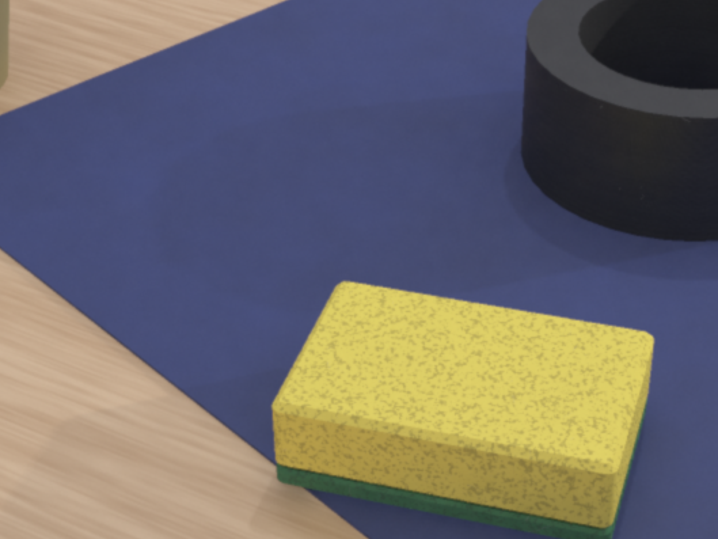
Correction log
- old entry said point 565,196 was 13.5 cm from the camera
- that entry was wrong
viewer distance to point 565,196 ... 58.1 cm
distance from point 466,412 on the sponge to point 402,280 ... 10.6 cm
